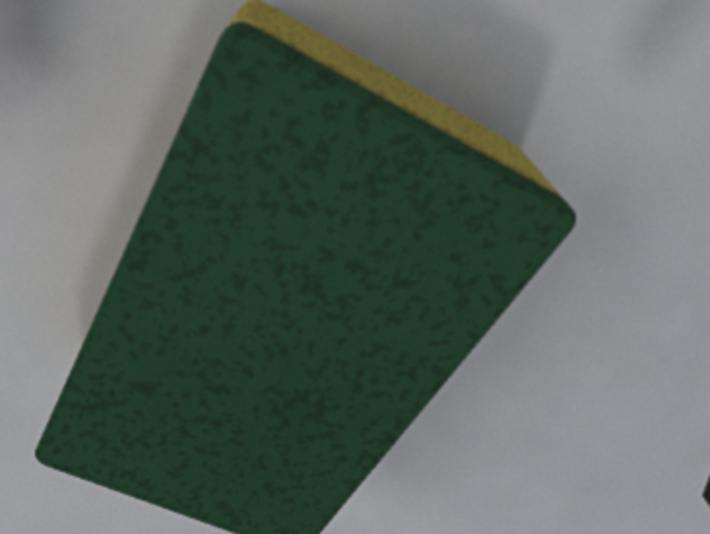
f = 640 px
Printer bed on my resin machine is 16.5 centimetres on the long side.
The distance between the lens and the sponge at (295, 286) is 10.5 centimetres.
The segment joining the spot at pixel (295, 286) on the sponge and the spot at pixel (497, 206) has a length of 3.4 centimetres.
